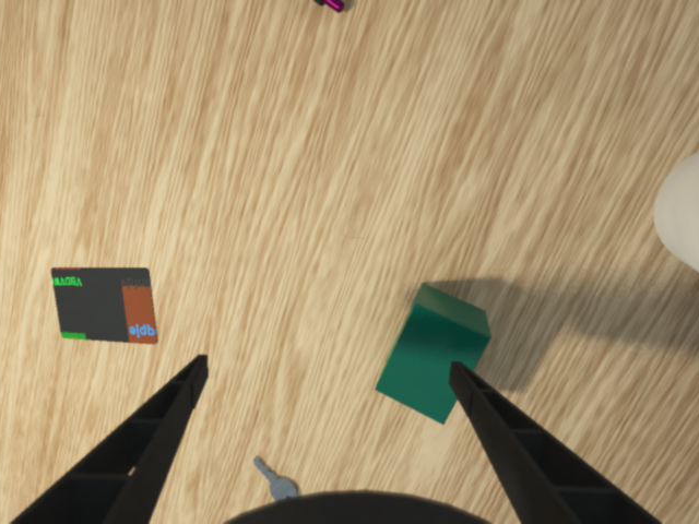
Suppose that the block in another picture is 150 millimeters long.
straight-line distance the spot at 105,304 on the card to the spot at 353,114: 213 millimeters
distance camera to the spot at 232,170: 254 millimeters
